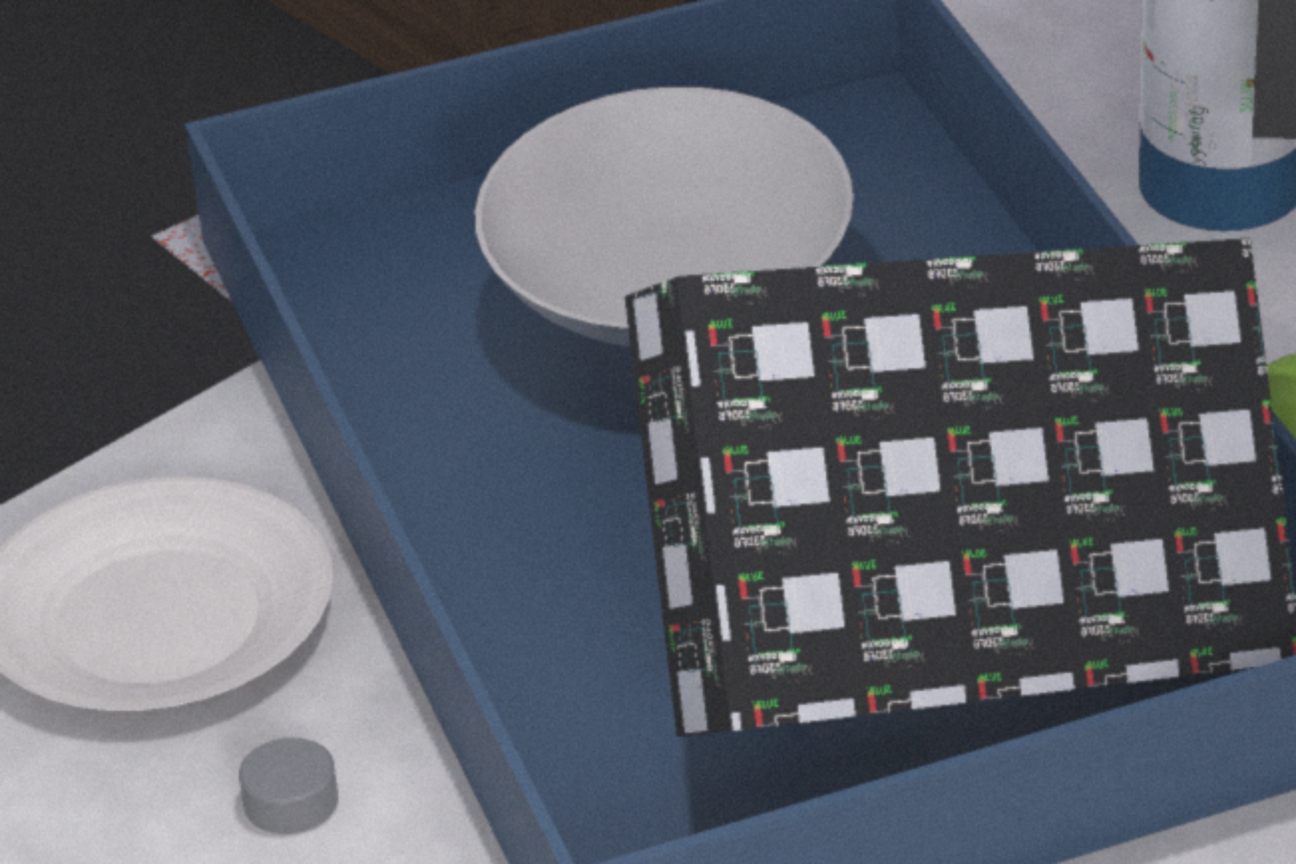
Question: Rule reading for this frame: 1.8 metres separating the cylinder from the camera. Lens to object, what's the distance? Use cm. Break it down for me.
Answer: Depth ≈ 180.0 cm (given)
There's nothing to calculate: the depth is 180.0 cm.
